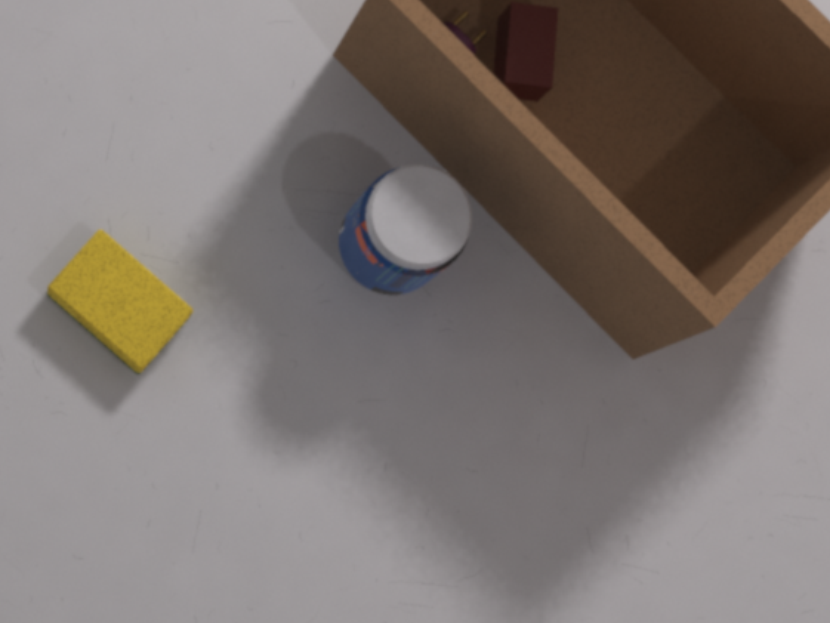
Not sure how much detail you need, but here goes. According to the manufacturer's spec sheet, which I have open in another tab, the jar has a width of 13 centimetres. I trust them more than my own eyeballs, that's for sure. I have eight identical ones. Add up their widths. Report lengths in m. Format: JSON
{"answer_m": 1.04}
